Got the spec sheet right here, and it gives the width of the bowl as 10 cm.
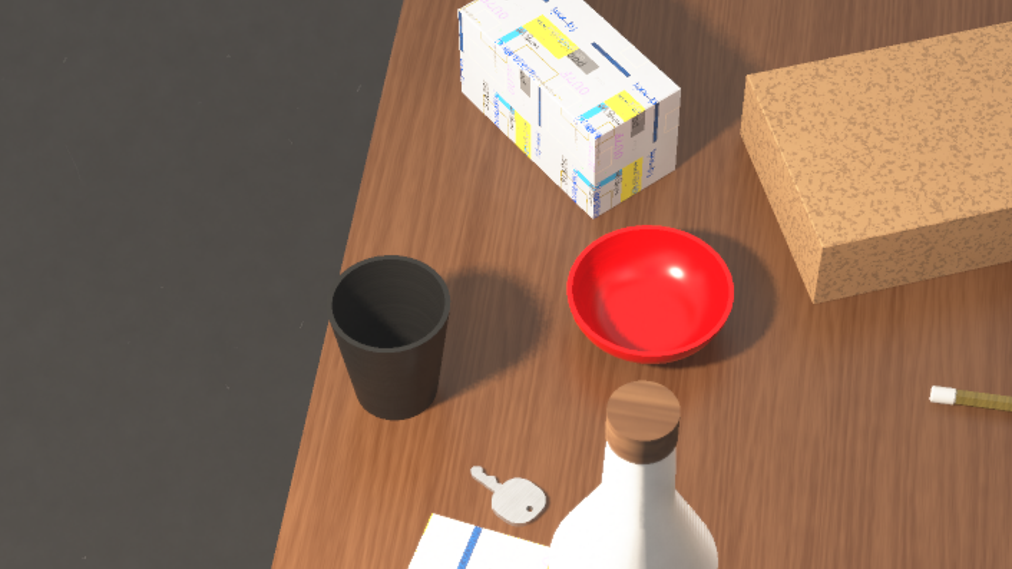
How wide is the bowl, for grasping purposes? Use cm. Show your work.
Actual size = 10.0 cm, as given
So the width is 10.0 cm.
